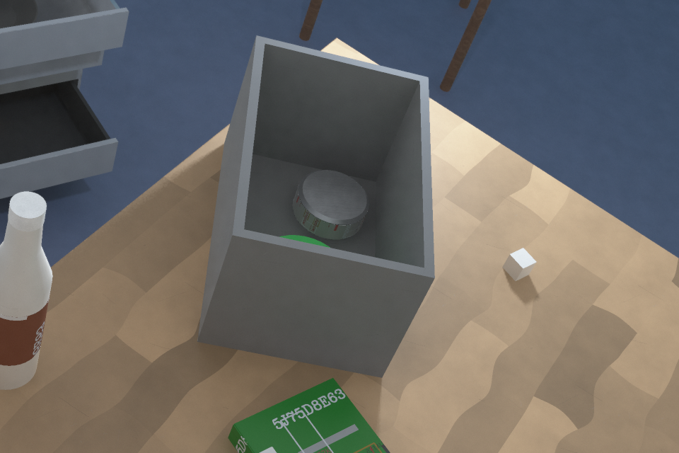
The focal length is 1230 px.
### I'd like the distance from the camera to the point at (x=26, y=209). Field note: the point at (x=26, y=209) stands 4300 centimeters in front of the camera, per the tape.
4300 centimeters can't be right. It looks like about 102.1 centimeters.

